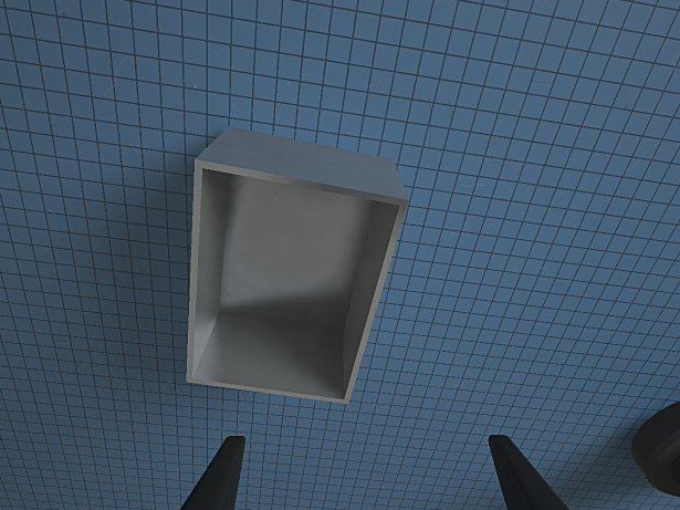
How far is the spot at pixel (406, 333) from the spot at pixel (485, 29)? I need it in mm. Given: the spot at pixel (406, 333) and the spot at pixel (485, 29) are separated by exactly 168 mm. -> 168 mm
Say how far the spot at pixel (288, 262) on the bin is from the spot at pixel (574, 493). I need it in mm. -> 308 mm
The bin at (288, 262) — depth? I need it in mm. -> 234 mm
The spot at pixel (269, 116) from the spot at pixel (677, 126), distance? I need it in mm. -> 195 mm
